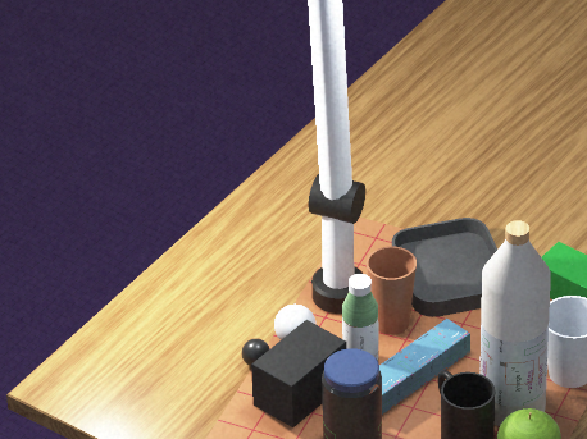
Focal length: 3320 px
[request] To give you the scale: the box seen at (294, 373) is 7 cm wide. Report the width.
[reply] 7 cm
